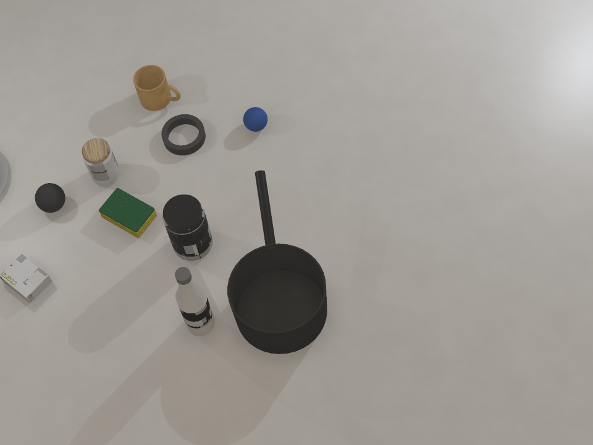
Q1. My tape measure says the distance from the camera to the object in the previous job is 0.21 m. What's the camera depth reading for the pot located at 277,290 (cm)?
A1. 218

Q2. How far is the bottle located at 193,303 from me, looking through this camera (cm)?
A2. 202

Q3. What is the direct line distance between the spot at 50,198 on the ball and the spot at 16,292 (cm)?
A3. 22

